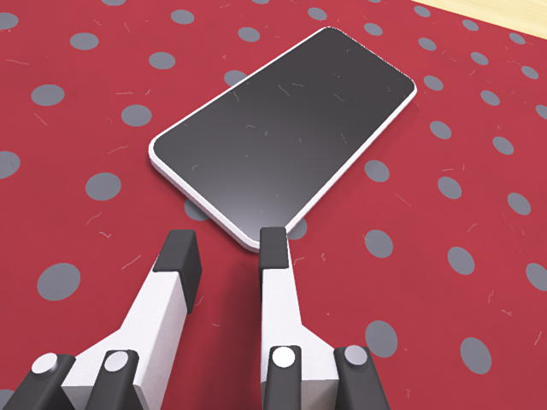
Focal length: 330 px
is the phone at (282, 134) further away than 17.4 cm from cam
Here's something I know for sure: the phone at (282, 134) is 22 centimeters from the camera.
yes
